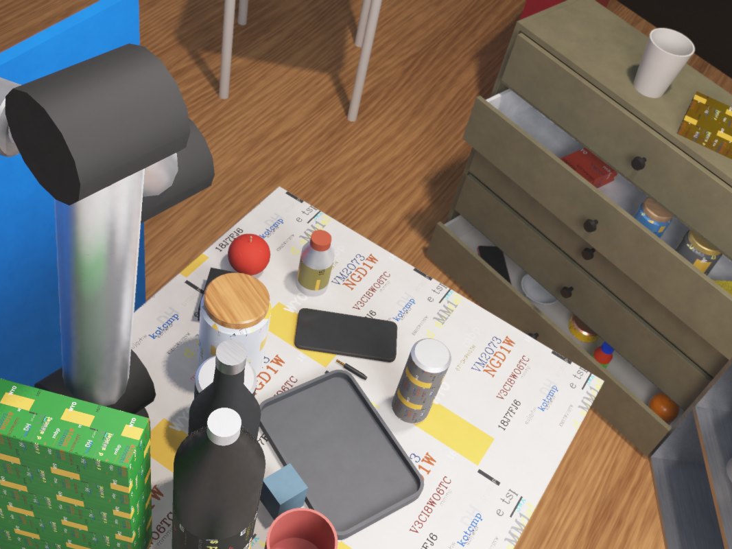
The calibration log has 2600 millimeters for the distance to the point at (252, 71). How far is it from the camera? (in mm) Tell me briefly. 2600 millimetres, as you mentioned.
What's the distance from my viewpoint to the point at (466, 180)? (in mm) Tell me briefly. Depth: 2078 millimetres.
